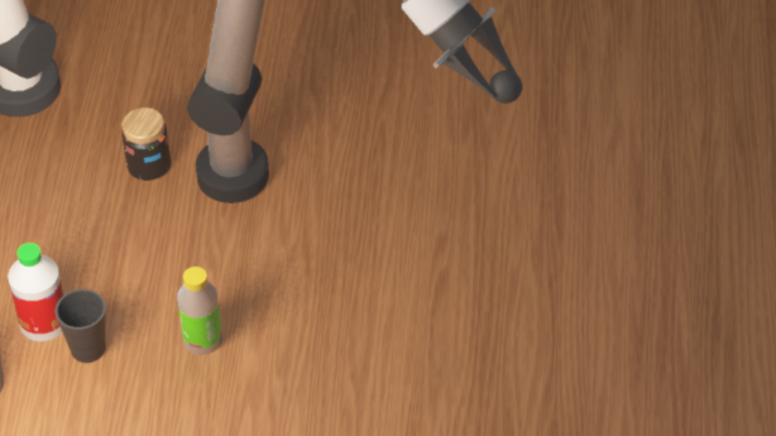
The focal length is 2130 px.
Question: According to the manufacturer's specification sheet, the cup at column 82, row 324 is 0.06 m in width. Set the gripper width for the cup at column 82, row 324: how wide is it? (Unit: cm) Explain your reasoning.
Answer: Actual size ≈ 6.0 cm (from the question)
So the width is 6.0 cm.
